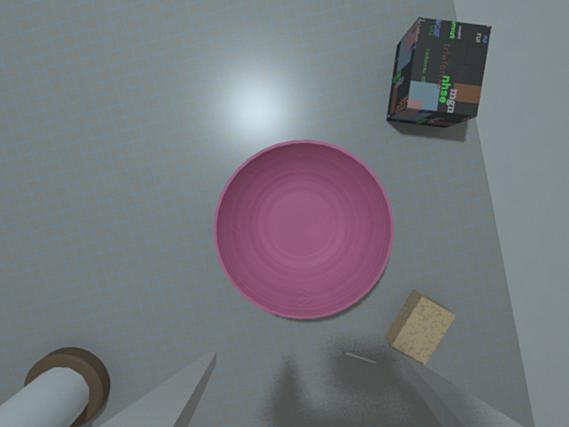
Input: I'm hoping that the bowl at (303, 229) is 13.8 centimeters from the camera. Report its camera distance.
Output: Approximately 39.2 centimeters
